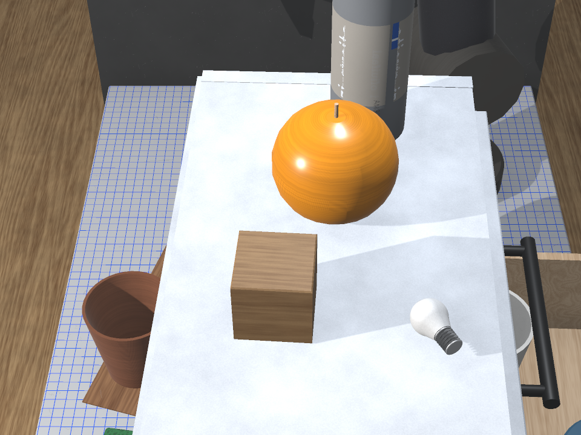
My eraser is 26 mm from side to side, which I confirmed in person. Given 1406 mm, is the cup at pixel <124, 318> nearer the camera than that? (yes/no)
yes

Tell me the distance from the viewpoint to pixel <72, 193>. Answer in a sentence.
Its depth is about 2252 mm.

